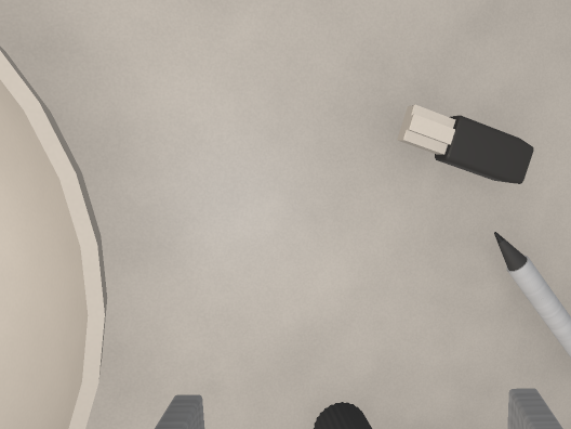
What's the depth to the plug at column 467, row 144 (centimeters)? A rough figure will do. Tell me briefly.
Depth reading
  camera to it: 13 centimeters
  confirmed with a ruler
Using the given value, 13 centimeters.
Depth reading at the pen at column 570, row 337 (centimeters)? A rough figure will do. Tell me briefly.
14 centimeters from the camera.
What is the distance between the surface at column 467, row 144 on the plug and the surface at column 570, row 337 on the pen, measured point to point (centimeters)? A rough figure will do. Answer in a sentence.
It comes to 6 centimeters.
